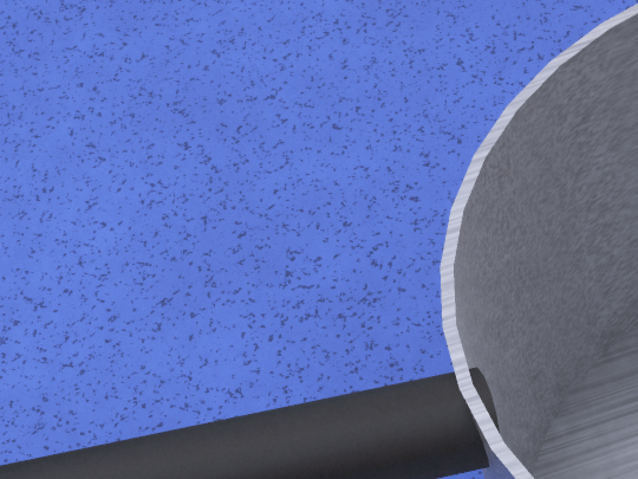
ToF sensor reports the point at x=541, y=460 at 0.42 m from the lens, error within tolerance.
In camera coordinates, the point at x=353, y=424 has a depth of 0.31 m.
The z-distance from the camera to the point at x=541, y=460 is 0.42 m.
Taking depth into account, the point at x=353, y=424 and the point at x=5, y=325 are 0.21 m apart.
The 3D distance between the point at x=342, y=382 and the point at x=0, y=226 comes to 0.13 m.
